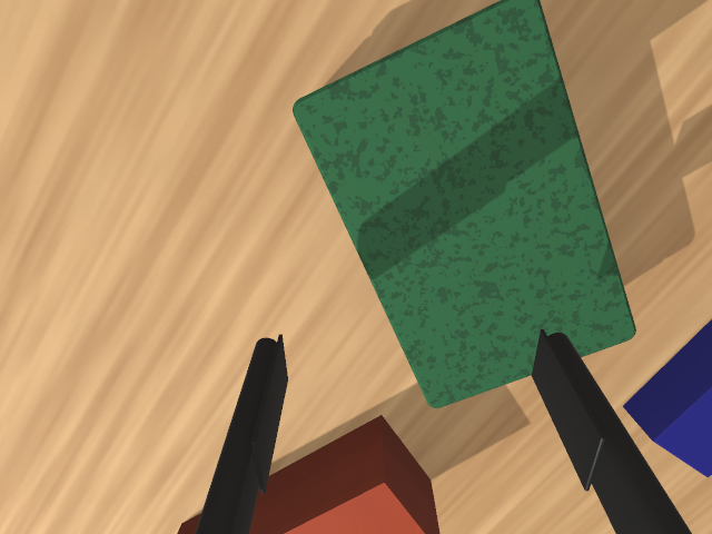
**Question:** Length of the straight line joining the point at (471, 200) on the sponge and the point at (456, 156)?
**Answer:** ~1.3 cm

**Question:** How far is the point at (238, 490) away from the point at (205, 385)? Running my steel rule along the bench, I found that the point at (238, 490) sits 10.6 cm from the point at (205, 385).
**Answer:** 10.6 cm

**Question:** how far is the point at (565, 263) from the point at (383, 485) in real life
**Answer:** ~8.8 cm

